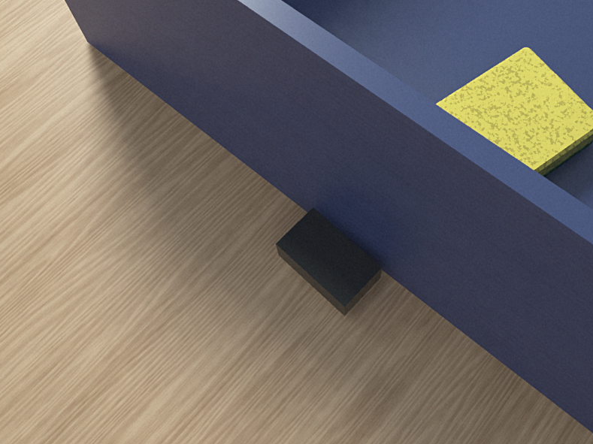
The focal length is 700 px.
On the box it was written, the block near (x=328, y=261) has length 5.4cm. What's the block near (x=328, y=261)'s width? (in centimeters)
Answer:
roughly 3.2cm
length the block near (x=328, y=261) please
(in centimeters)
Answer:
5.4cm
